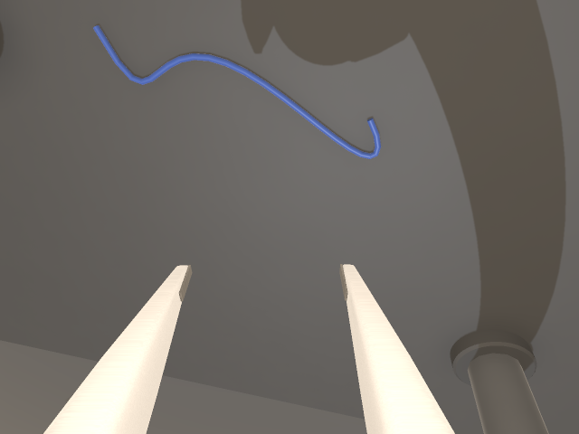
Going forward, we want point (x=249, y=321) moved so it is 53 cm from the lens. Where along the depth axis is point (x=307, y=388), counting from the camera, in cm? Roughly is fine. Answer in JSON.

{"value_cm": 55}

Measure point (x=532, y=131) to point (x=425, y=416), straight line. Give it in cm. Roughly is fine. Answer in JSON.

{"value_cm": 29}

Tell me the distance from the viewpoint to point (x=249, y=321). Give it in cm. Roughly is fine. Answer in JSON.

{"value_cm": 49}

